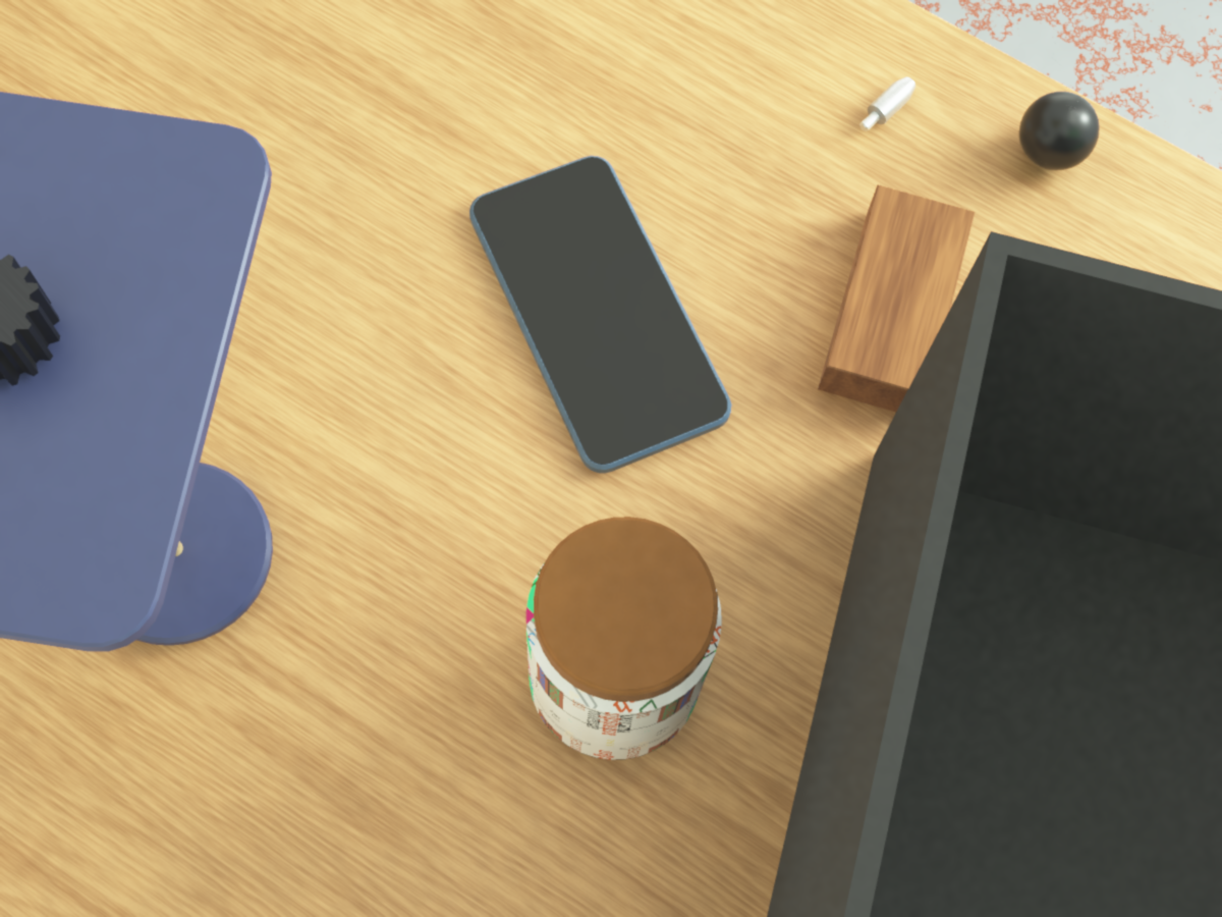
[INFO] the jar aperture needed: 3 inches
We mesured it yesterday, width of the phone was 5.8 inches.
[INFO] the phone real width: 5.8 inches
